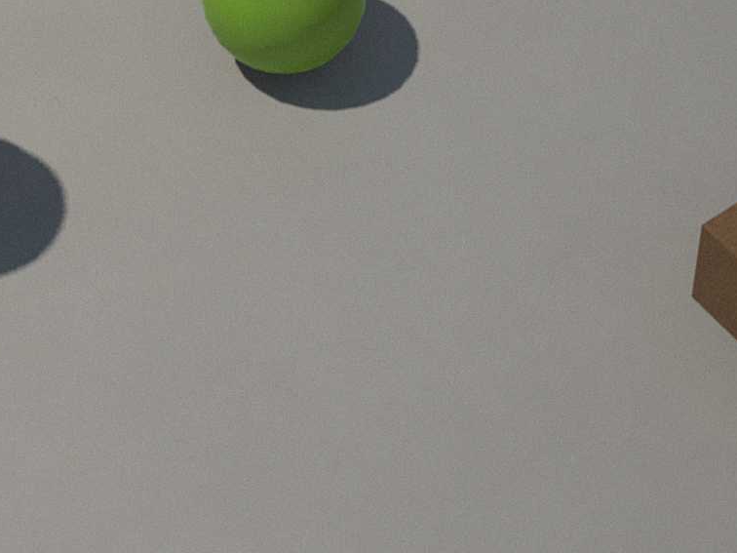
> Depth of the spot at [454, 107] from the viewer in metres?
1.228 m
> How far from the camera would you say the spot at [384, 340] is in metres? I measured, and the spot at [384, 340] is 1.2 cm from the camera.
I think there's been a mix-up: it looks like 1.156 m, not 1.2 cm.
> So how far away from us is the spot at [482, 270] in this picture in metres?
1.177 m
